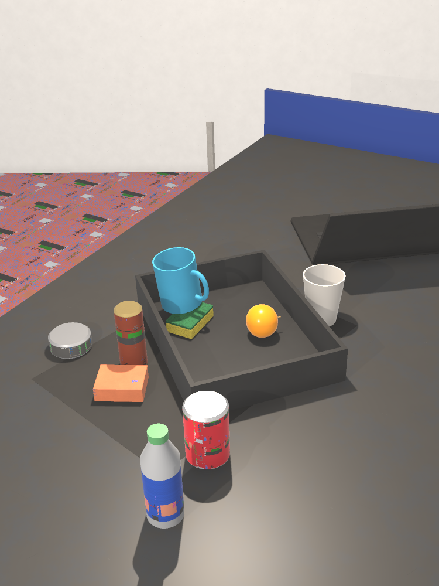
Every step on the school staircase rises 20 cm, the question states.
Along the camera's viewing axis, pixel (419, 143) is 222.6 cm out.
